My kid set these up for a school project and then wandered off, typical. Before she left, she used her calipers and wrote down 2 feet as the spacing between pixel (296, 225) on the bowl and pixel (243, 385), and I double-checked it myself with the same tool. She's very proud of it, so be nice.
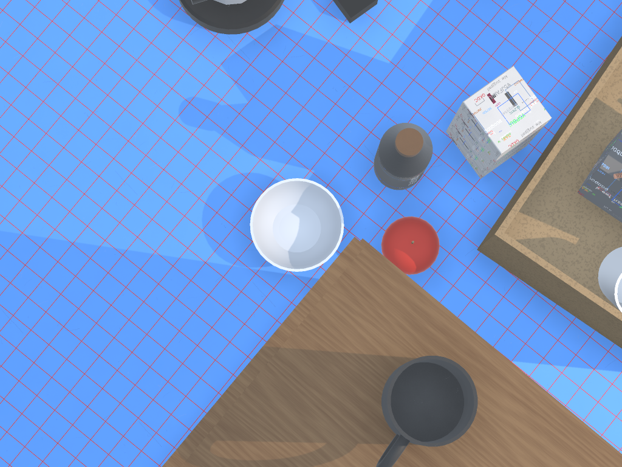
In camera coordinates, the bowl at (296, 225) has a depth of 7.5 feet.
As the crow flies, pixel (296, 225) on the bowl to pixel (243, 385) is 2 feet.
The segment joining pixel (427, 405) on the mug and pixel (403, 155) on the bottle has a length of 1.6 feet.
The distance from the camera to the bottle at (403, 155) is 6.9 feet.
